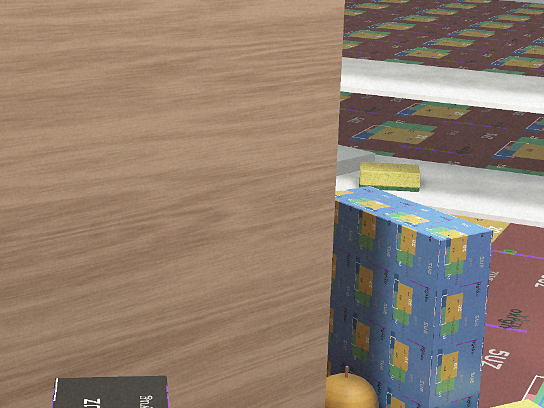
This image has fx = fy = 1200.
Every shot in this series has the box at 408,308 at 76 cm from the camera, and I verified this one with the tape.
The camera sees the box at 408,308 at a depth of 76 cm.
